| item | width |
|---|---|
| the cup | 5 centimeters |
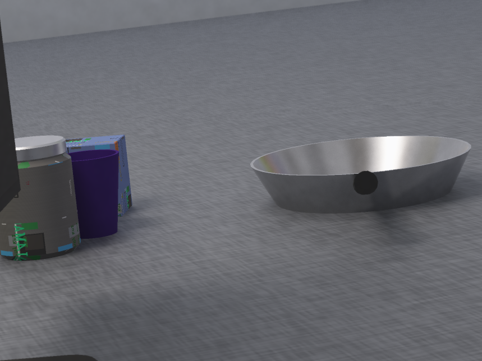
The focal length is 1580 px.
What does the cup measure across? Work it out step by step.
Real span = 5.0 cm (as stated)
No estimate is needed, so the answer is 5.0 cm.
